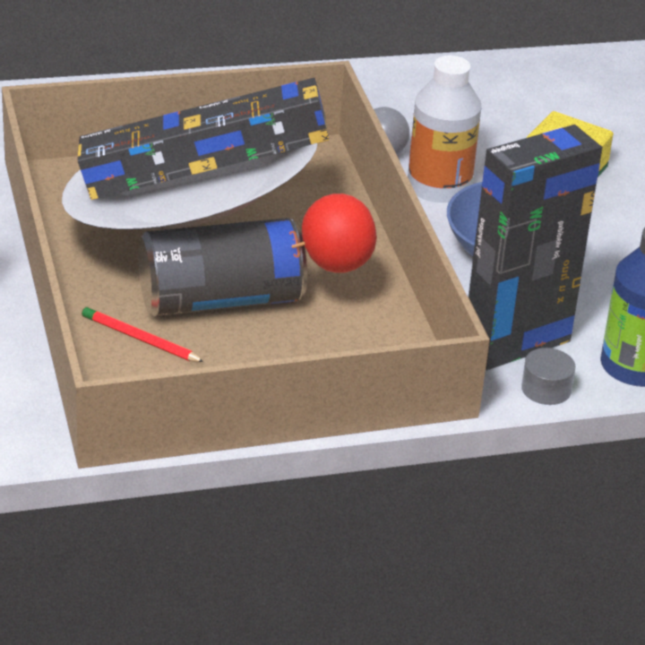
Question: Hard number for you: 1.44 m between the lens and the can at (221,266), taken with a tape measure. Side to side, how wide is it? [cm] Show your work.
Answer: Distance from the camera = 144.0 cm (as stated)
Edge pixels: (218, 224), (227, 308)
Span in pixels = √((227 - 218)² + (308 - 224)²) = 84 px
Focal length ≈ 2040 px
Physical span = distance from the camera · span in pixels / focal length = 144.0 · 84 / 2040 = 5.9 cm
